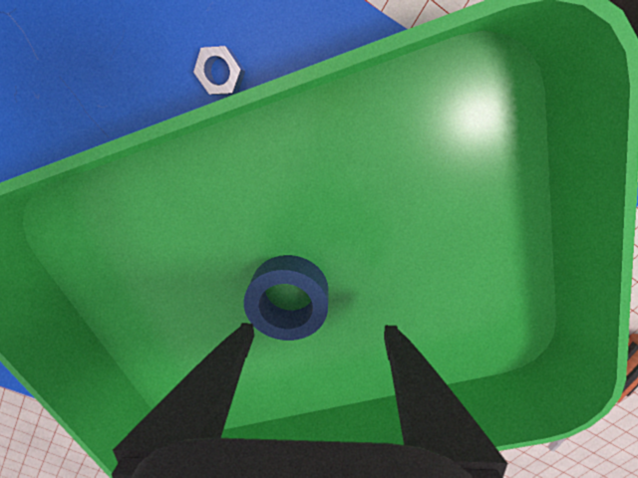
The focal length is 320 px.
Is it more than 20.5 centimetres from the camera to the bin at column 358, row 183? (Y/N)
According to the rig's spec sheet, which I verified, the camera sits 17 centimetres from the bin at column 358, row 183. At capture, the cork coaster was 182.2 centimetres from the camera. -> N
